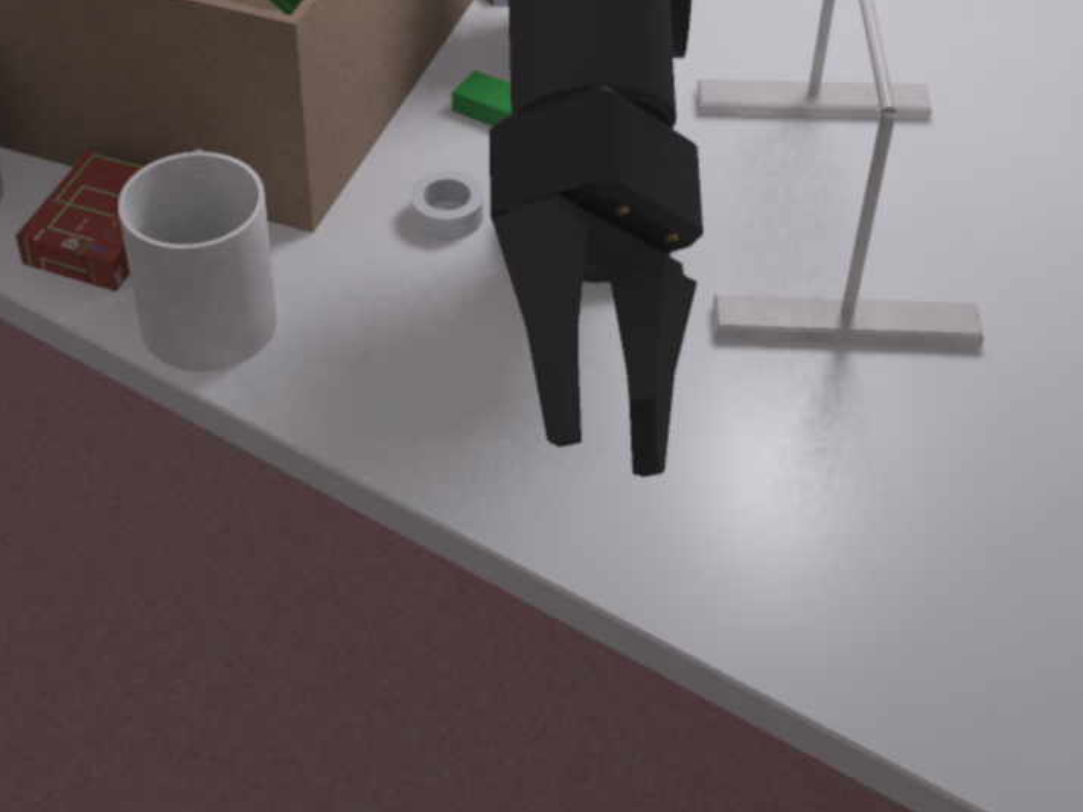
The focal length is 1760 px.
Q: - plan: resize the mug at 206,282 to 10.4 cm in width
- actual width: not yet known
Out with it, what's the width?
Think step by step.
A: Distance from the camera: about 105.3 cm
Edges: (130, 274), (269, 248)
Span in pixels = sqrt((269 - 130)^2 + (274 - 248)^2) = 141 px
Physical span = distance from the camera * span in pixels / focal length = 105.3 * 141 / 1760 = 8.4 cm
